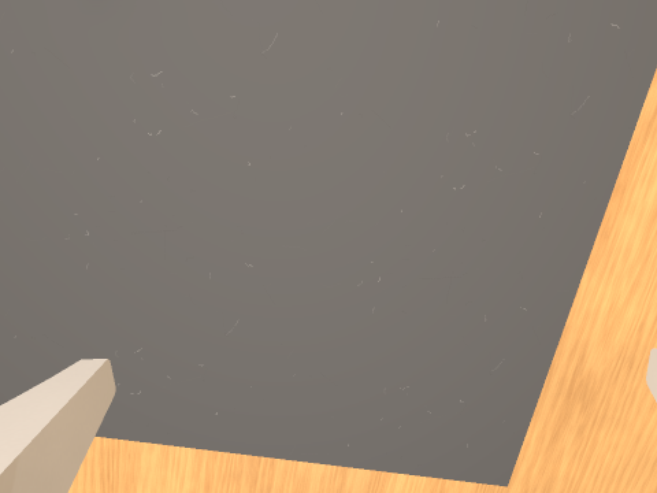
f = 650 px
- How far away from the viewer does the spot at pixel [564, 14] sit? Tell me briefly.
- 30.1 centimeters.
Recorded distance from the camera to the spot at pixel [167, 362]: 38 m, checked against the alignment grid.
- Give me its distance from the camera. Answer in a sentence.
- About 37.9 centimeters, going by the photo. Is 38 m a typo?
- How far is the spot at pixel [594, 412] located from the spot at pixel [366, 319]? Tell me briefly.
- About 15.8 centimeters.
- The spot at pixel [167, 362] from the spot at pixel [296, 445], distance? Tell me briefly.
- approx 9.5 centimeters
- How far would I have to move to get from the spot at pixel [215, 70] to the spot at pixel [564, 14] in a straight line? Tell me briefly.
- Just about 16.9 centimeters.
